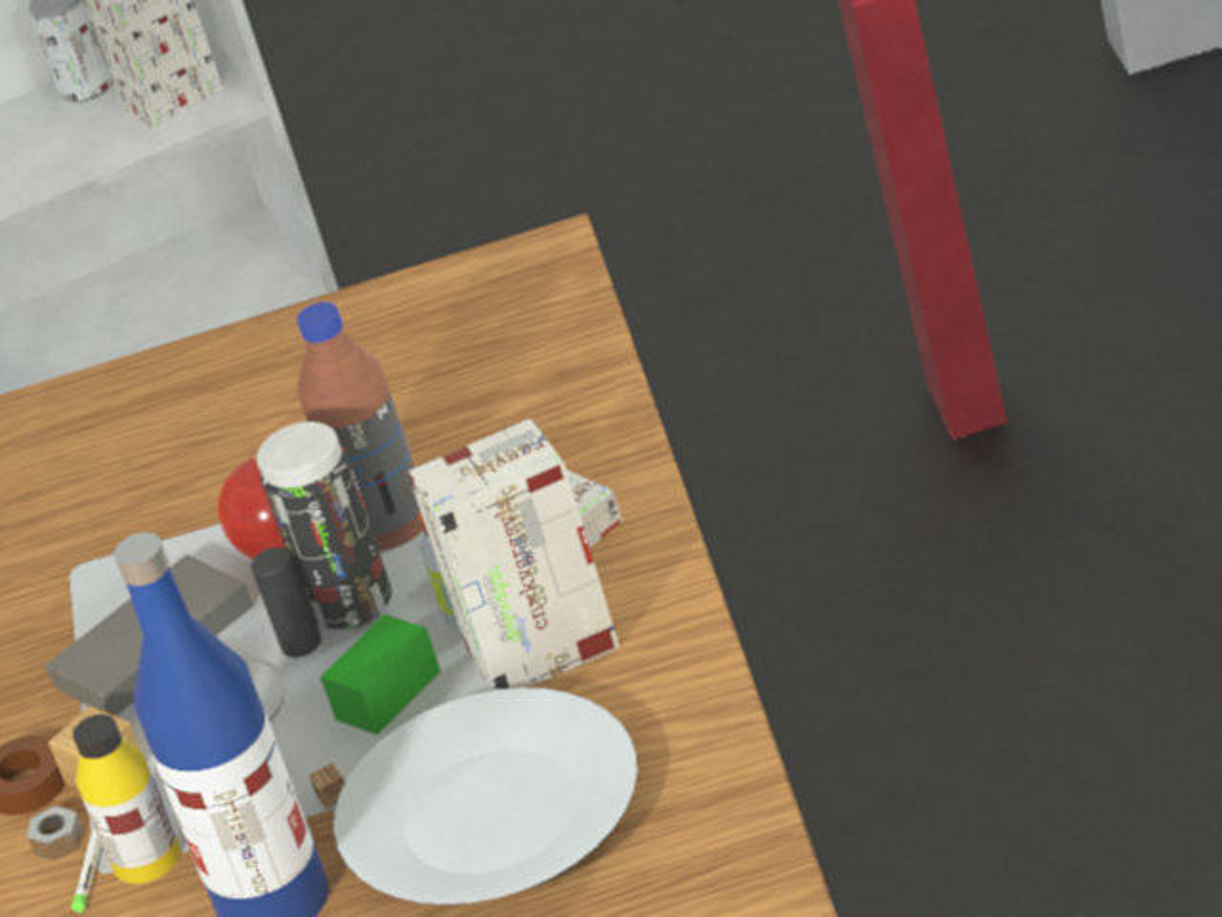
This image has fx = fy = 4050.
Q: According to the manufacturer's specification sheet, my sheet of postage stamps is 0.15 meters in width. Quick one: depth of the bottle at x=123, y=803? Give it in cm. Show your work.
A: Physical size ≈ 4.7 cm
Edges: (87, 811), (155, 784)
Apparent size = √((155 - 87)² + (811 - 784)²) = 73 px
Depth = focal length × physical size / apparent size = 4050 × 4.7 / 73 = 260.8 cm
